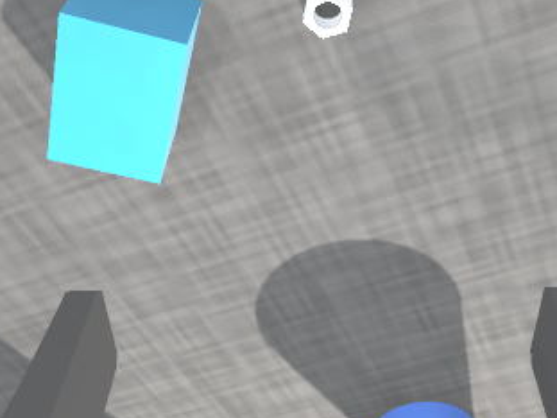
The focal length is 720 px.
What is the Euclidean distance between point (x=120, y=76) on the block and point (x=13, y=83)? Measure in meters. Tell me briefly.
The distance is about 0.055 m.
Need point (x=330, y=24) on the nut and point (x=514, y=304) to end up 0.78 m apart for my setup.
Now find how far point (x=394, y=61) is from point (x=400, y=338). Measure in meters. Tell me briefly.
They're about 0.131 m apart.
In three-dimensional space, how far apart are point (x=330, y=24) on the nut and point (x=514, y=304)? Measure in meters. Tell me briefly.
About 0.145 m, straight-line.
